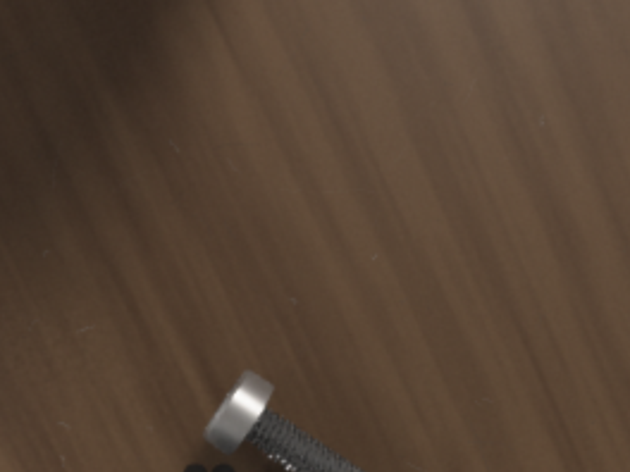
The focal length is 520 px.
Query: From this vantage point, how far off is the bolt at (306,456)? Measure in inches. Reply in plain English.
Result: Seen from the camera, the bolt at (306,456) lies at a depth of 5.4 inches.
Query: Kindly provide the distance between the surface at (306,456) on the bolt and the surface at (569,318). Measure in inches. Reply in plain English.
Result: The segment joining the surface at (306,456) on the bolt and the surface at (569,318) has a length of 3.4 inches.
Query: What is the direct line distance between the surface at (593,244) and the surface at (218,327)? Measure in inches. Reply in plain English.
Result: The straight-line distance between the surface at (593,244) and the surface at (218,327) is 4.4 inches.
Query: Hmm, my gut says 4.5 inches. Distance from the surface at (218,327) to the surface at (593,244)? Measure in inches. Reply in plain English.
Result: Measured in 3D, the distance from the surface at (593,244) to the surface at (218,327) is 4.4 inches.
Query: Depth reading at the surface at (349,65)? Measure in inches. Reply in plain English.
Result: The camera sees the surface at (349,65) at a depth of 6.1 inches.
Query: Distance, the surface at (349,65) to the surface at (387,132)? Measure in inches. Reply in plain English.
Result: Going straight from the surface at (349,65) to the surface at (387,132) covers 0.9 inches.
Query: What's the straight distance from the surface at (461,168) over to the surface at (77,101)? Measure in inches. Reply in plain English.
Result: A string stretched from the surface at (461,168) to the surface at (77,101) would measure 4.5 inches.
